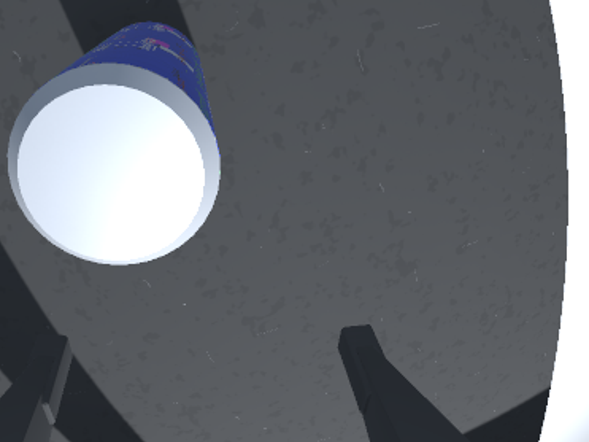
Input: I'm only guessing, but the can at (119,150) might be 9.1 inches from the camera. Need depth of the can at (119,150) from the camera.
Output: 3.9 inches
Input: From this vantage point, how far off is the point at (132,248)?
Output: 4.4 inches
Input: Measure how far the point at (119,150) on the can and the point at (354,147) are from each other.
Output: 7 inches
